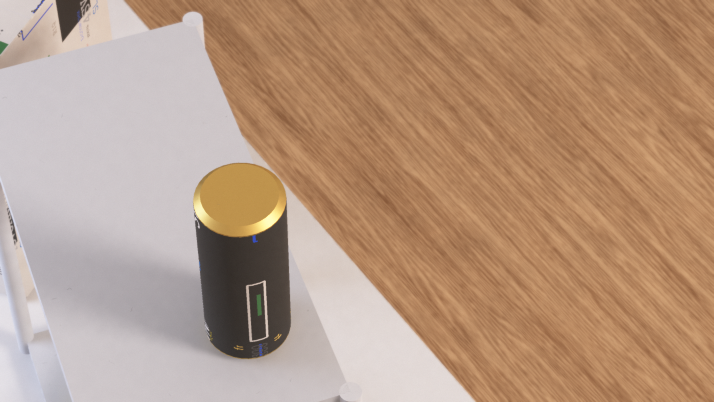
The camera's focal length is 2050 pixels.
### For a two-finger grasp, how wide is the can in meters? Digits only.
0.052

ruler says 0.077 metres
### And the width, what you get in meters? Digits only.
0.077

